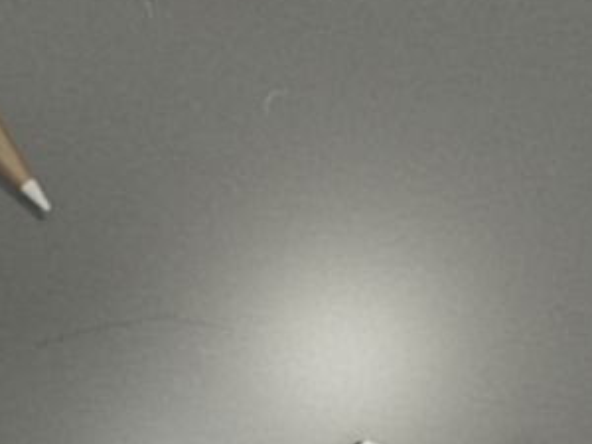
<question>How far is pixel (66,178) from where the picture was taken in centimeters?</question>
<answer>14.9 centimetres</answer>
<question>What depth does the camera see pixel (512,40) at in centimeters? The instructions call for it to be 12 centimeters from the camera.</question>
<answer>16.9 centimetres</answer>
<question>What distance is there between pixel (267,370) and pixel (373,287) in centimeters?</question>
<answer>2.2 centimetres</answer>
